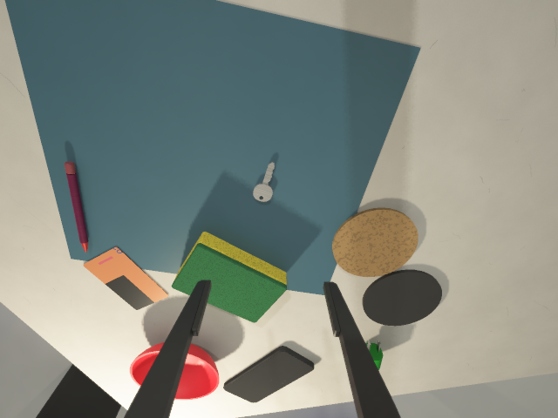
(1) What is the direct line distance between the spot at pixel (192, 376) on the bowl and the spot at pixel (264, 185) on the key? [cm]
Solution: approx. 32.8 cm
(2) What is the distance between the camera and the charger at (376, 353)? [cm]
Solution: approx. 35 cm
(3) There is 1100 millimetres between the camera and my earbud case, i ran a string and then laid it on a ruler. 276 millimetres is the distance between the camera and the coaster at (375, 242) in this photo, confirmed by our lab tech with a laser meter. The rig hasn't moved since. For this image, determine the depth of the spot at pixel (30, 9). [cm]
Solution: approx. 18.5 cm
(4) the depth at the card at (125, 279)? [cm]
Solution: approx. 30.9 cm
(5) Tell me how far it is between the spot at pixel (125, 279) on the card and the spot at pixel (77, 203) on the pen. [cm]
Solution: approx. 10.5 cm
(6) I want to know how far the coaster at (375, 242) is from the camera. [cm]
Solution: 27.6 cm
